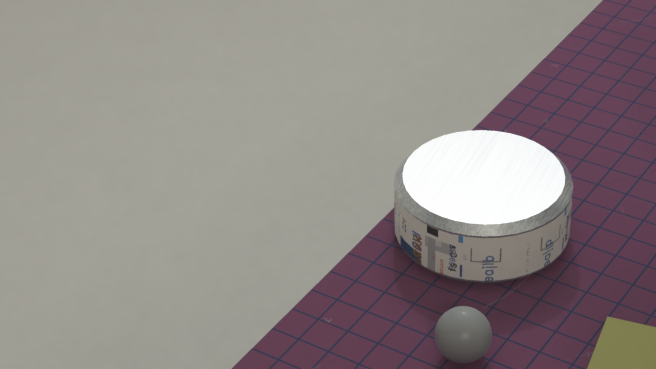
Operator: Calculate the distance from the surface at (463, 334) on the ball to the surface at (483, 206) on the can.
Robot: 76 millimetres
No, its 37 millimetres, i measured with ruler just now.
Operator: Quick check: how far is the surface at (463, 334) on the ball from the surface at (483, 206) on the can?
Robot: 37 millimetres
